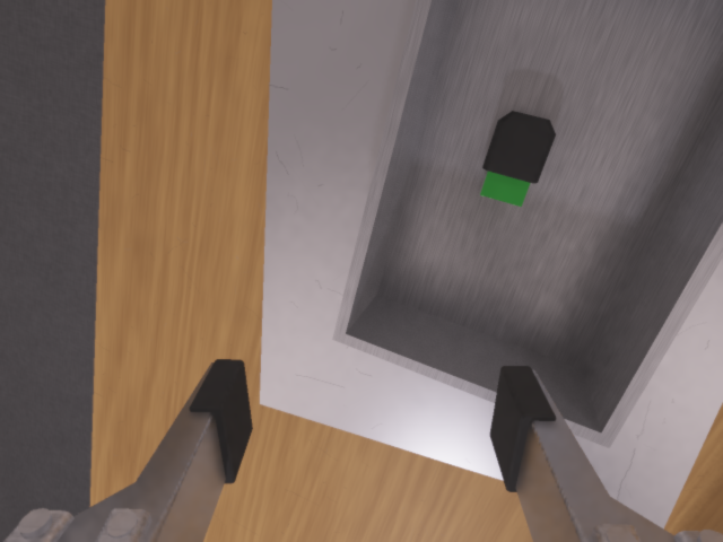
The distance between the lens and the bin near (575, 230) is 24.3 centimeters.
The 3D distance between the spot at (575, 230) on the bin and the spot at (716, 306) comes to 8.3 centimeters.
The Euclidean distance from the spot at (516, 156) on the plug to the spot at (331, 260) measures 13.3 centimeters.
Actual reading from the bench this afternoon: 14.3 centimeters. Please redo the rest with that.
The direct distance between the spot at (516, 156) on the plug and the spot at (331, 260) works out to 14.3 centimeters.
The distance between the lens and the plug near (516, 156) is 24.3 centimeters.
